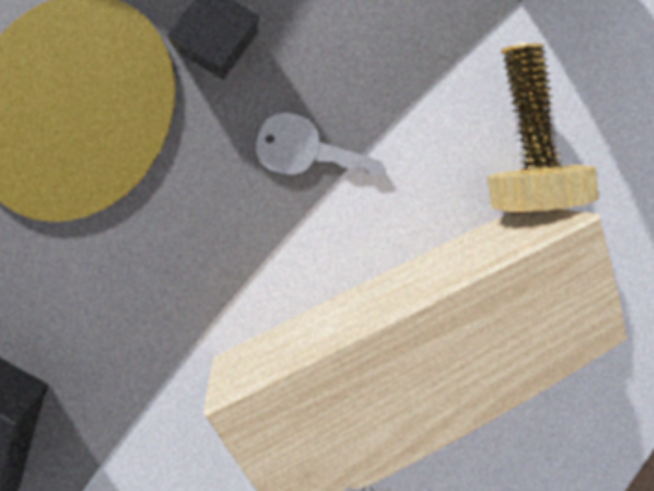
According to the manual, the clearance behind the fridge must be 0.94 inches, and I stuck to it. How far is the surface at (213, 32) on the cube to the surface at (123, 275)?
4.1 inches
